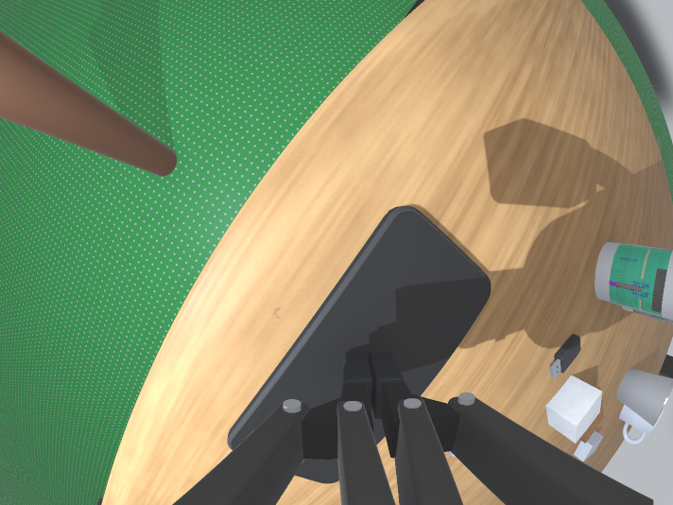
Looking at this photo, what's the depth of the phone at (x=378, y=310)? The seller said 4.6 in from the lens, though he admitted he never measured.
roughly 4.4 in
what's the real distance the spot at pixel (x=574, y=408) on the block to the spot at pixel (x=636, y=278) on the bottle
roughly 4.4 in
